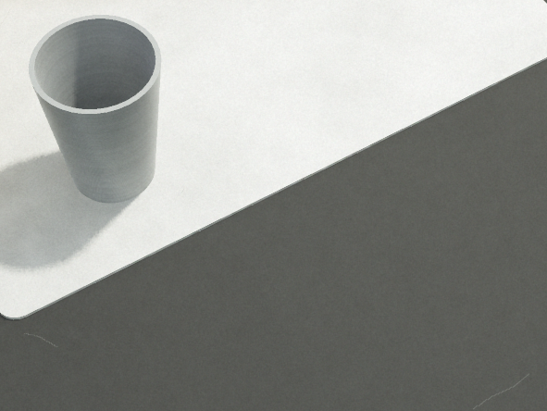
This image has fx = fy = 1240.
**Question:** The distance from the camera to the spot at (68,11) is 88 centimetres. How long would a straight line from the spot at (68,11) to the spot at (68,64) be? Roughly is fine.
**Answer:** around 14 centimetres

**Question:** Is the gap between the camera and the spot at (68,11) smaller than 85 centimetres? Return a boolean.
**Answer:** false

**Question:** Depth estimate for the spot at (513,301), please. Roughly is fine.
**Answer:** around 75 centimetres

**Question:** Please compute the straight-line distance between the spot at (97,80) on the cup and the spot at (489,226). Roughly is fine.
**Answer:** around 26 centimetres

